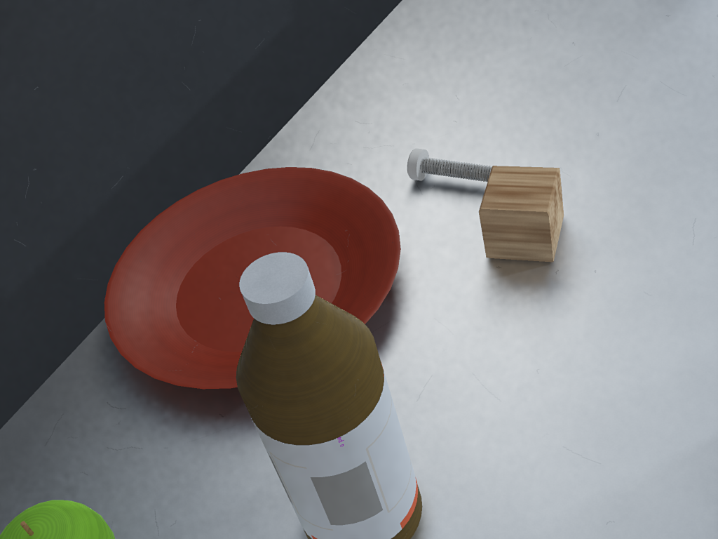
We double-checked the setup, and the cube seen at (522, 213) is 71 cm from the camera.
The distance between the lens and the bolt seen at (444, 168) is 81.2 cm.
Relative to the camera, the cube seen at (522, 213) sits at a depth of 71 cm.
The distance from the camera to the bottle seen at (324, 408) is 49.7 cm.
